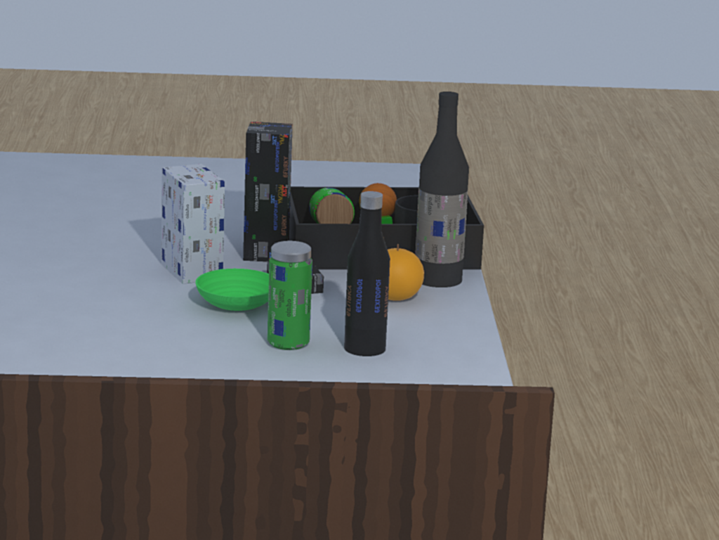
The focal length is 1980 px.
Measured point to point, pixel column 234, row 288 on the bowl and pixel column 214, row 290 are 0.03 meters apart.
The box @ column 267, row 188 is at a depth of 3.12 meters.
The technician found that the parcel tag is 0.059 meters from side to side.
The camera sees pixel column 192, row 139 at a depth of 6.69 meters.
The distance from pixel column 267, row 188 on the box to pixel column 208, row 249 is 0.15 meters.
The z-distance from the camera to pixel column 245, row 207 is 3.13 meters.
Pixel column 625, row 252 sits 5.76 meters from the camera.
